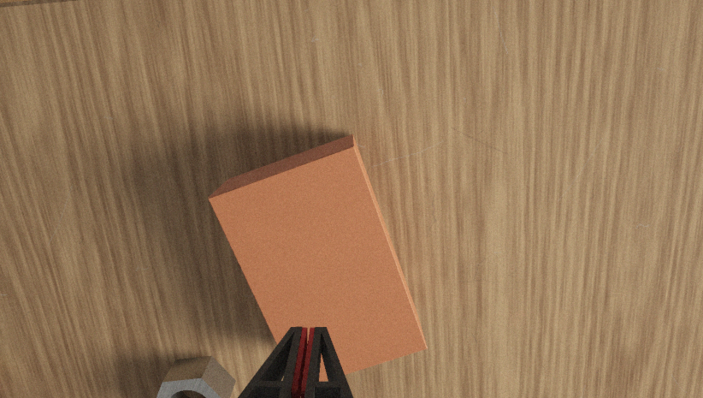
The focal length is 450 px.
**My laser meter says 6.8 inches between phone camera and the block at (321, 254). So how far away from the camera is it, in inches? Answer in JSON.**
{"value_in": 6.8}

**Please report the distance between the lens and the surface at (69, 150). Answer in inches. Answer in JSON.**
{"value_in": 7.5}

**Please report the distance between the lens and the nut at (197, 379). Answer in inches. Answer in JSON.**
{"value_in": 8}

